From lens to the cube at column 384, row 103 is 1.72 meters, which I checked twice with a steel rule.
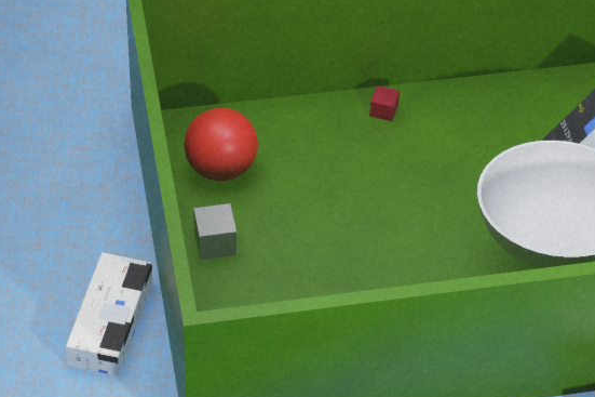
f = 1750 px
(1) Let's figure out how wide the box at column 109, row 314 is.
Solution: 0.05 meters
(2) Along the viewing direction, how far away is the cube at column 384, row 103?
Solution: 1.72 meters
